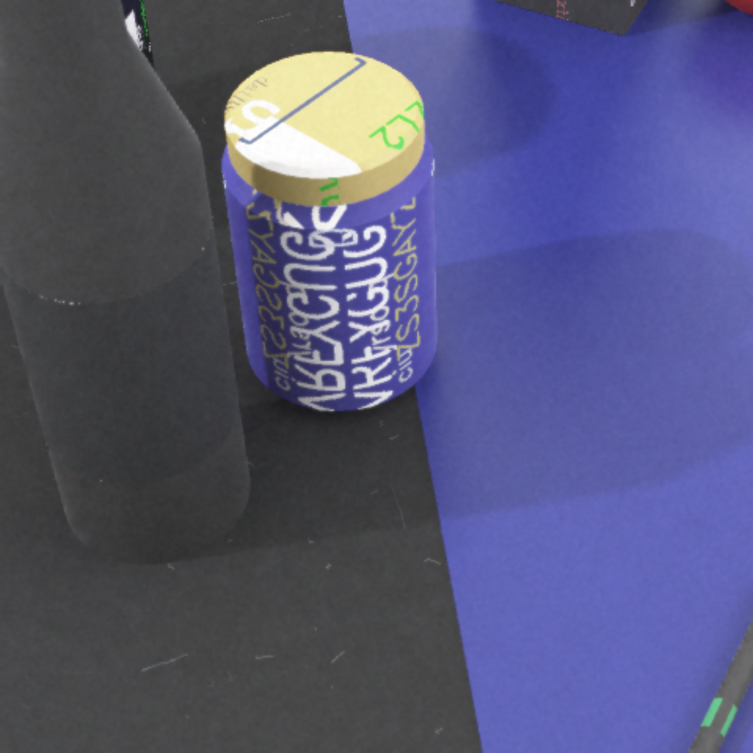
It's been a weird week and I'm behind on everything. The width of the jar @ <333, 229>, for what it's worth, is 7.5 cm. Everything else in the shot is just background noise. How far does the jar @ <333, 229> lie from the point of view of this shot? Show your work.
Actual size = 7.5 cm (from the question)
Edges: (230, 233), (433, 229)
Apparent size = √((433 − 230)² + (233 − 229)²) = 203 px
Focal length ≈ 1740 px
Depth = focal length × actual size ÷ apparent size = 1740 × 7.5 ÷ 203 = 64.3 cm
